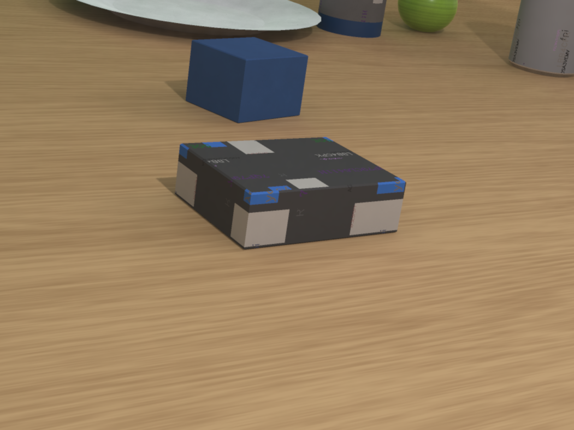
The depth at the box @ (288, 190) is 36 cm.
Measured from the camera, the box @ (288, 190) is 36 cm away.
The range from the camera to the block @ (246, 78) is 50 cm.
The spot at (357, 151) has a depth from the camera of 50 cm.
